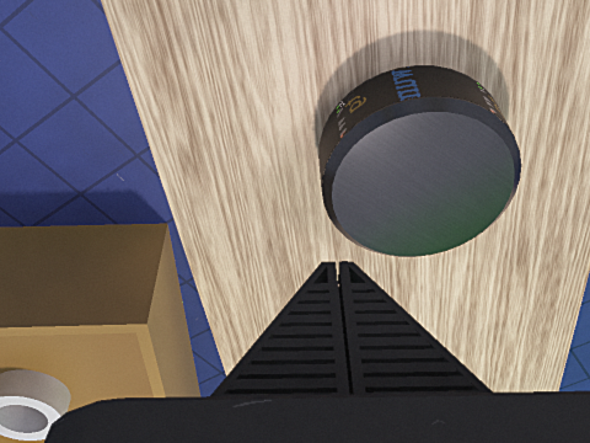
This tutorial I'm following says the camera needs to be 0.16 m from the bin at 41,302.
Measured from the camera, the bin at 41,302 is 0.277 m away.
